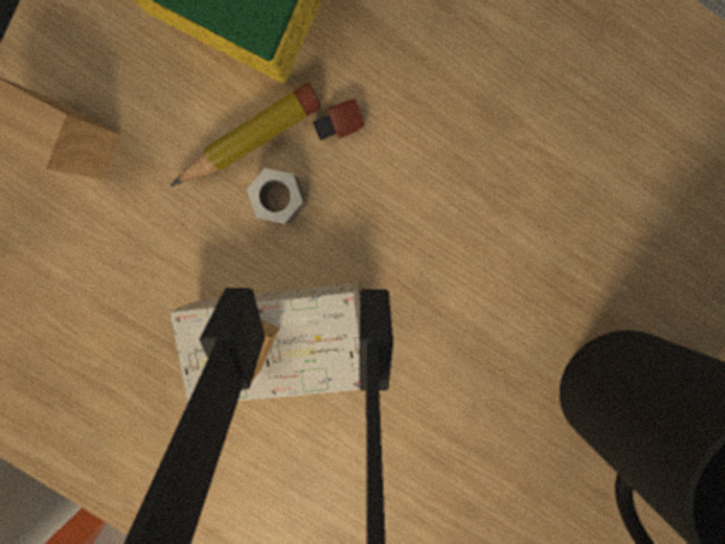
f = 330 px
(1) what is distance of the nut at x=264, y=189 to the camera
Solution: 217 mm.
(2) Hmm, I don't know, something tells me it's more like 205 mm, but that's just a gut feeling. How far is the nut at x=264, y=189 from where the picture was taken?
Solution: 217 mm.
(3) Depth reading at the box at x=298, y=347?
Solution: 205 mm.
